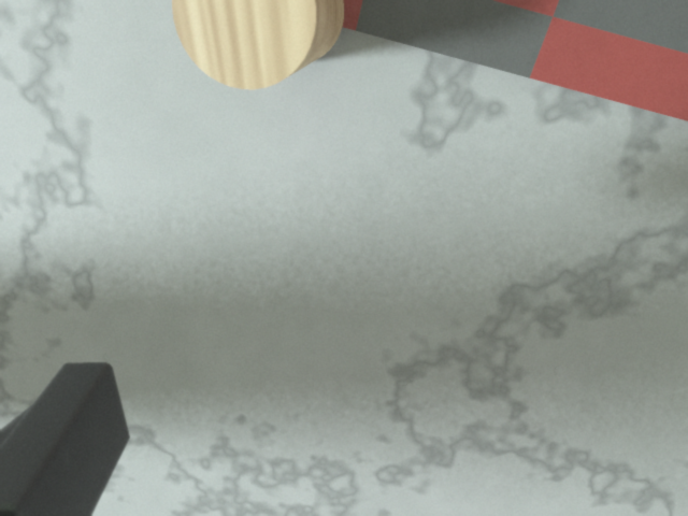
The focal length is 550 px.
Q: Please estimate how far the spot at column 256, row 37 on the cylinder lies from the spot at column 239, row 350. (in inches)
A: It's about 5.7 in.
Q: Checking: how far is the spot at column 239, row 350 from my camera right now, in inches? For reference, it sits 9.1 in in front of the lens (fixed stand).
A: According to the information above, 9.1 in.
